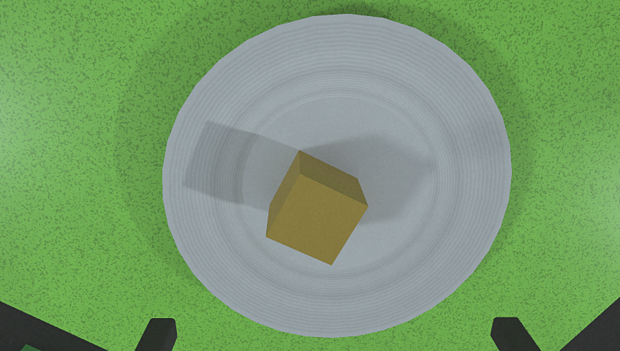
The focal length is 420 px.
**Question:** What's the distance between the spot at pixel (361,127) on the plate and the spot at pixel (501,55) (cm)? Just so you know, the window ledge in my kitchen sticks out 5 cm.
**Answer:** 8 centimetres

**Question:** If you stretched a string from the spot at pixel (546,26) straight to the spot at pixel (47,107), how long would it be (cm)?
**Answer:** 25.8 centimetres

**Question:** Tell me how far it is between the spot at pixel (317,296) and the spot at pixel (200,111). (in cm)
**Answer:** 12.8 centimetres

